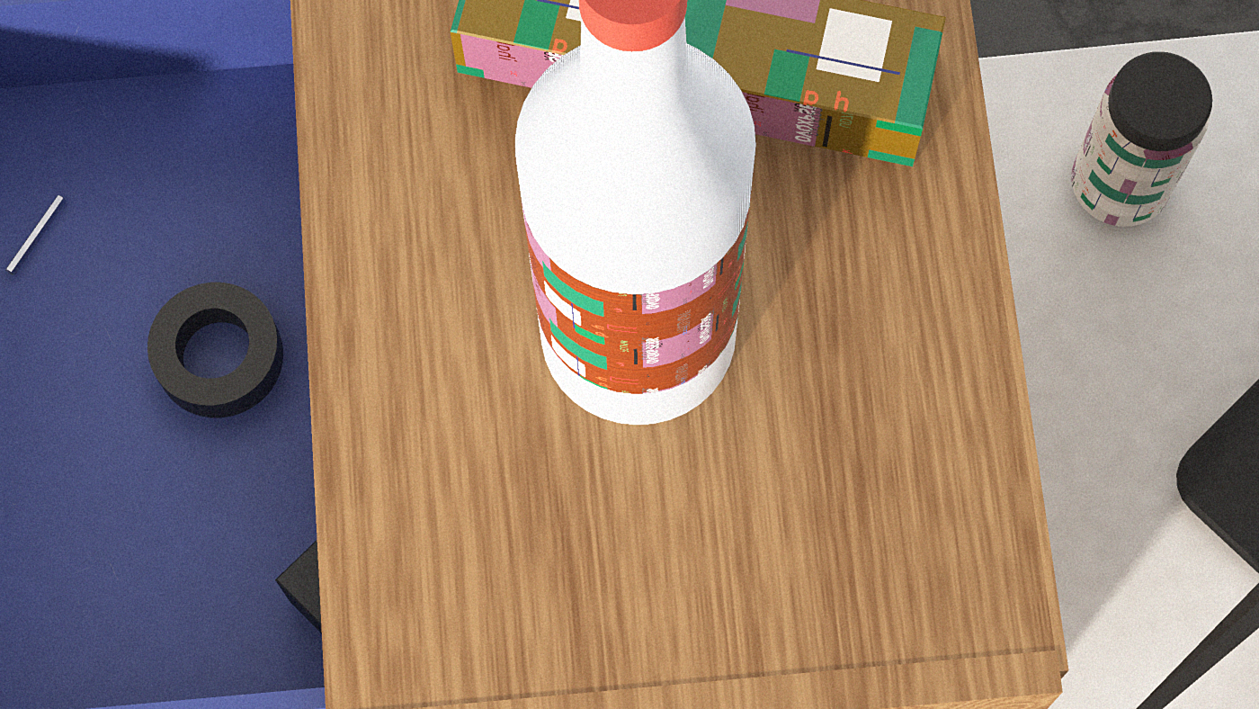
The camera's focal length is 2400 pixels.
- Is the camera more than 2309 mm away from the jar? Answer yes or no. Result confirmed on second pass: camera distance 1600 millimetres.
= no
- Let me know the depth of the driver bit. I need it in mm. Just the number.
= 1264
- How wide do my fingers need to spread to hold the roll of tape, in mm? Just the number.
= 65
